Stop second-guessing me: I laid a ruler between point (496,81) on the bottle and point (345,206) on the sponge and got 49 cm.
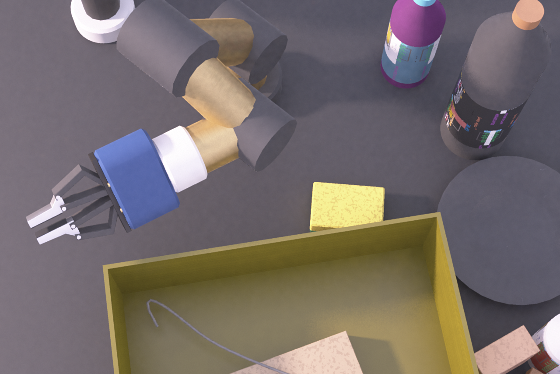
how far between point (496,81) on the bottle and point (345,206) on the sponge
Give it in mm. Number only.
490
